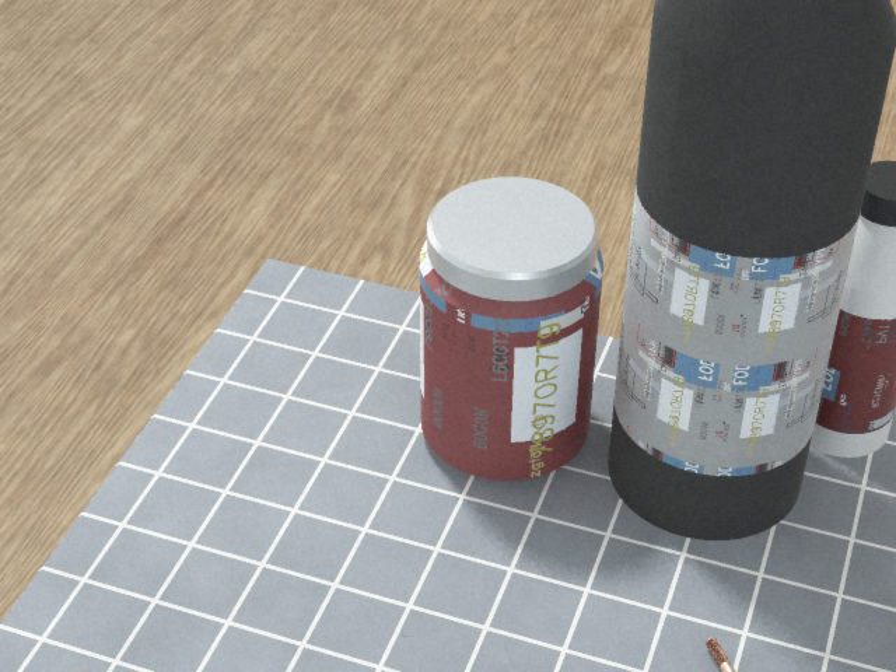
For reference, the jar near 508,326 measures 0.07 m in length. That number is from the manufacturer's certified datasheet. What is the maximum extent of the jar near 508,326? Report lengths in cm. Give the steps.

True span: about 7.0 cm (as stated)
Answer: 7.0 cm
